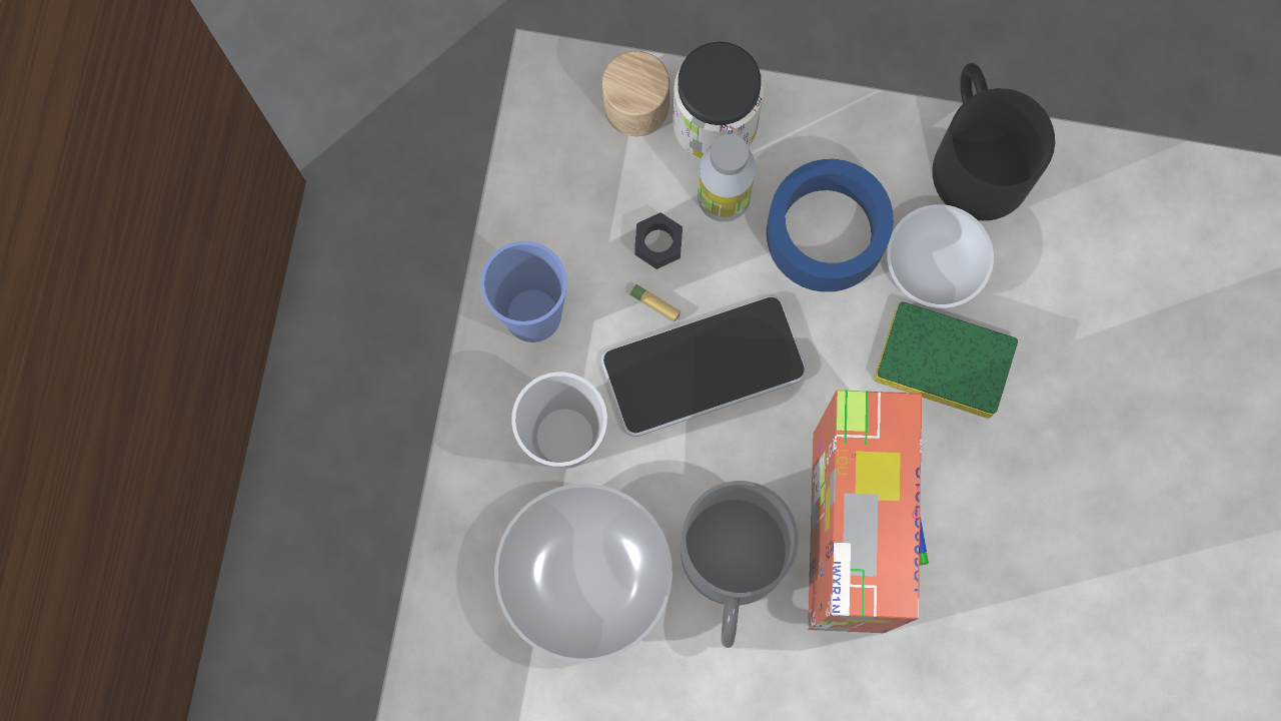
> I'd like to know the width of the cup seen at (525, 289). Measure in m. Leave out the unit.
0.08
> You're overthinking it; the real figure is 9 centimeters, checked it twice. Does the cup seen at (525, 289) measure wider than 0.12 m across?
No.
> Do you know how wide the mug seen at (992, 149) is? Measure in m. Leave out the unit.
0.11
